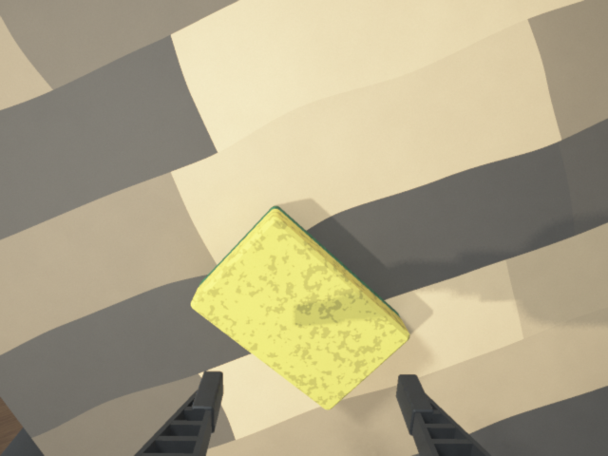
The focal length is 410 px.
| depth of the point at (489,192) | 209 mm |
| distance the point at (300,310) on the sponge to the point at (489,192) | 113 mm |
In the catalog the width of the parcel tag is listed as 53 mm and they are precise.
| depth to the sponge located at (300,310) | 196 mm |
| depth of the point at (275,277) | 190 mm |
